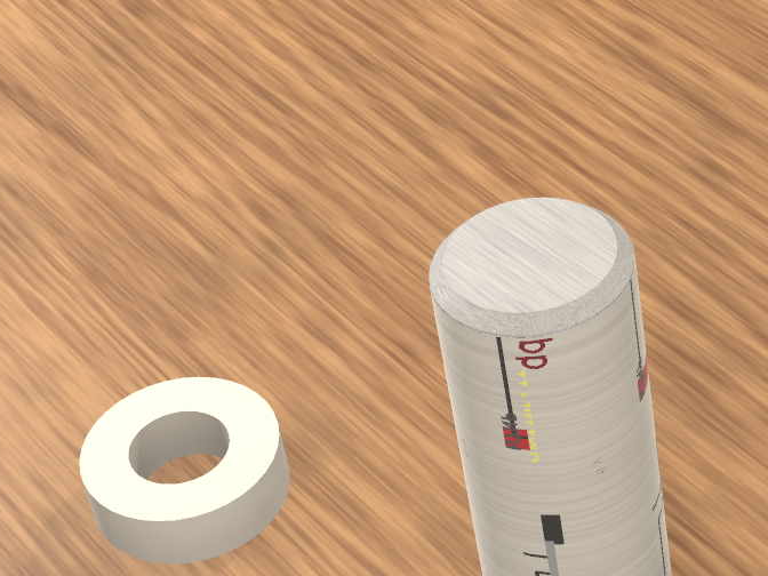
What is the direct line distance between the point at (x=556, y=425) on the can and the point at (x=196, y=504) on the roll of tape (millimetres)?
152

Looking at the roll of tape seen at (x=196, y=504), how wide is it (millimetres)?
62

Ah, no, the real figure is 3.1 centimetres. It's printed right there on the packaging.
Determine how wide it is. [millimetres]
31

